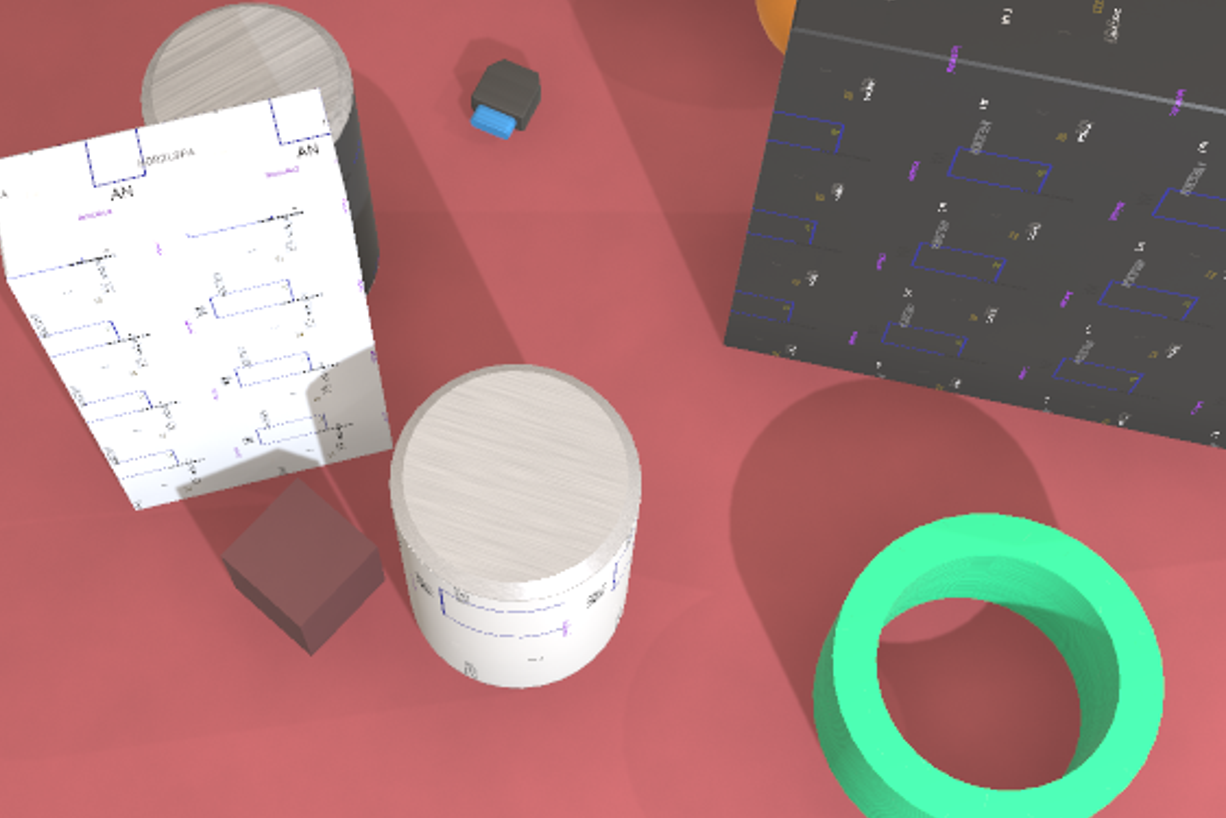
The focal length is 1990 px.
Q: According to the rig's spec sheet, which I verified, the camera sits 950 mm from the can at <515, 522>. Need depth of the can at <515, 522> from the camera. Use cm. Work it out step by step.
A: Depth = 95.0 cm (as stated)
Answer: 95.0 cm
